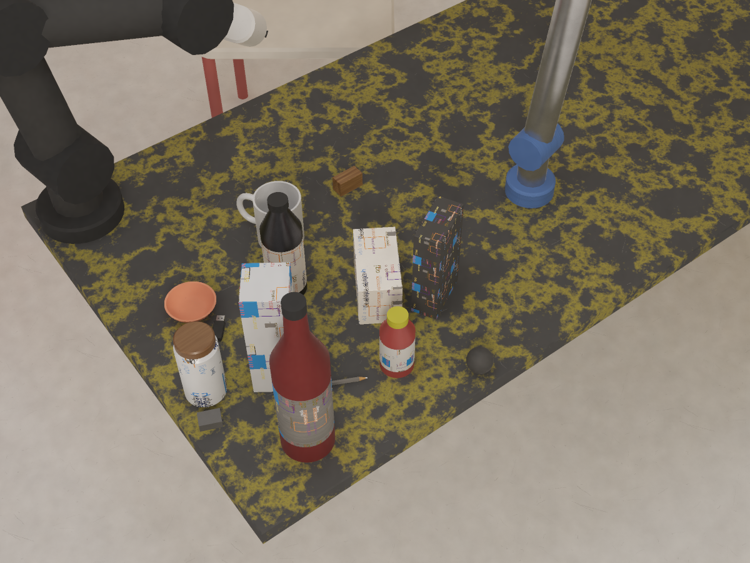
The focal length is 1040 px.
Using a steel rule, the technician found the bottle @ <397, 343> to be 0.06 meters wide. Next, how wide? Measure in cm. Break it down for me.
Actual size = 6.0 cm (your figure)
So the width is 6.0 cm.
